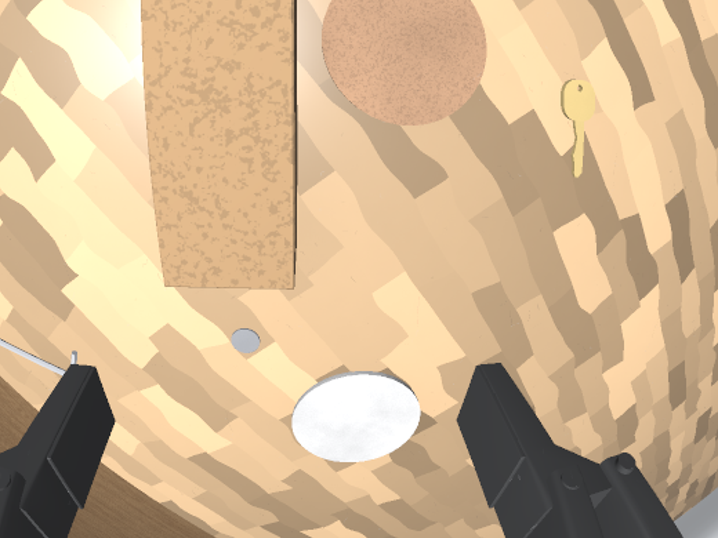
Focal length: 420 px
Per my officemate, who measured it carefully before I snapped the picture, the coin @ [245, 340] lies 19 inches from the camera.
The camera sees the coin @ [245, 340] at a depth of 19 inches.
